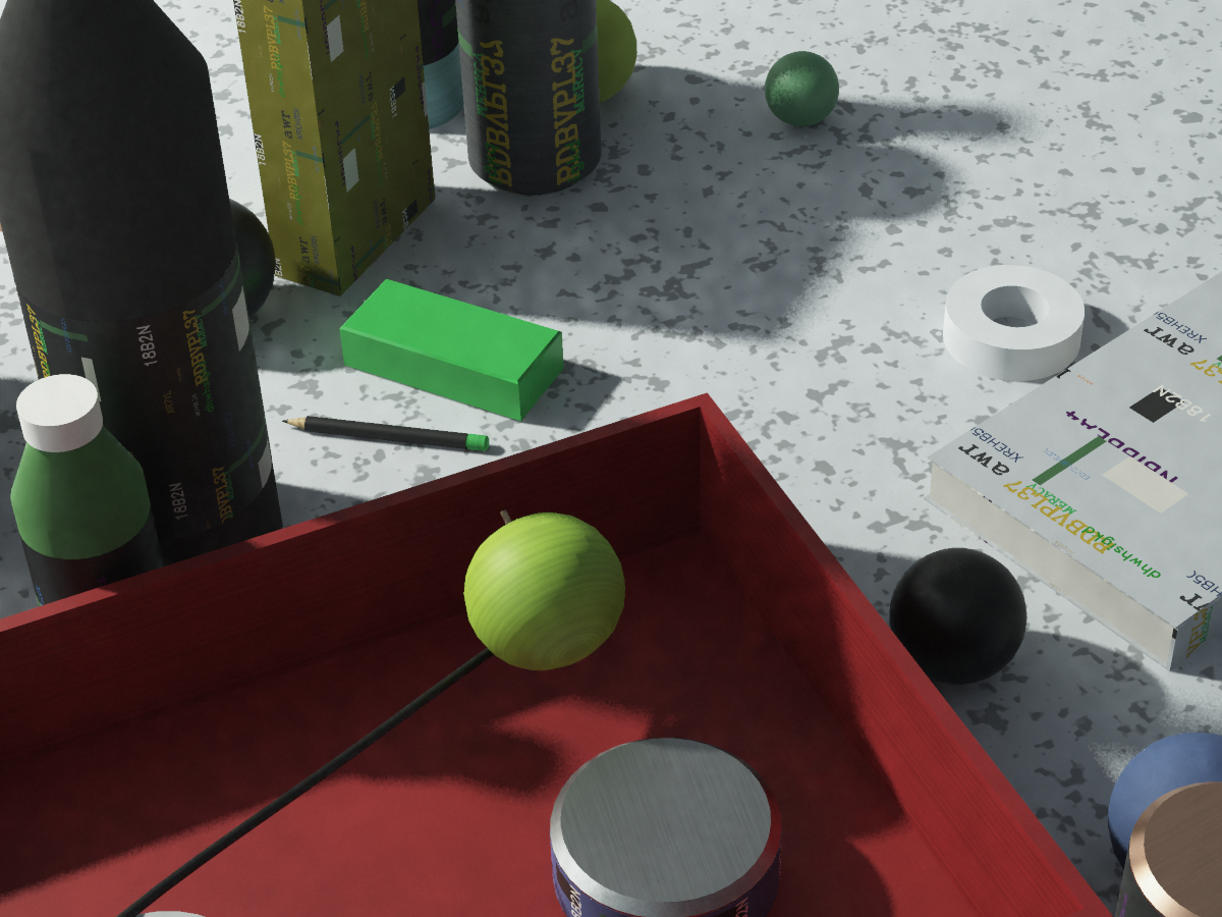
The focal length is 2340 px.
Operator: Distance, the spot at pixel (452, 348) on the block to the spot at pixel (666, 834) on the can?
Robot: 31.5 centimeters
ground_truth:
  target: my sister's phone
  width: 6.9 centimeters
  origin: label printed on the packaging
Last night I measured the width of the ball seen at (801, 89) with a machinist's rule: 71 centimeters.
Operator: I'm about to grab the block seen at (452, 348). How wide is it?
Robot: 4.7 centimeters
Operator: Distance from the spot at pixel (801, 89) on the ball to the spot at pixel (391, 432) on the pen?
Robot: 31.5 centimeters
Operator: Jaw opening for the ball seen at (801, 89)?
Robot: About 3.9 centimeters, going by the photo. Is 71 centimeters a typo?
